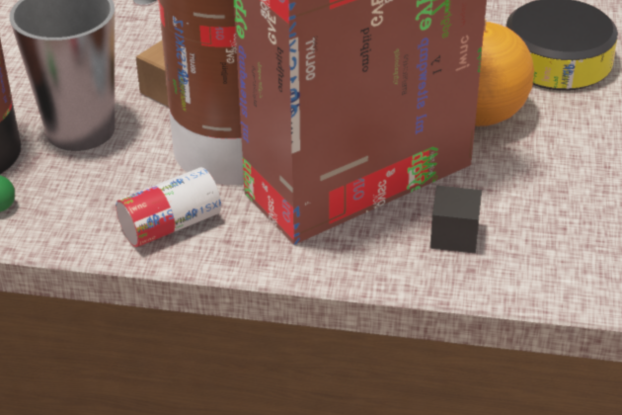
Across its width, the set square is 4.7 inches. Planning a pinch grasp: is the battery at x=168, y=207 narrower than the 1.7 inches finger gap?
yes
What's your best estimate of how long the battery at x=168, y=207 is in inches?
The longest visible dimension of the battery at x=168, y=207 is 2.6 inches.
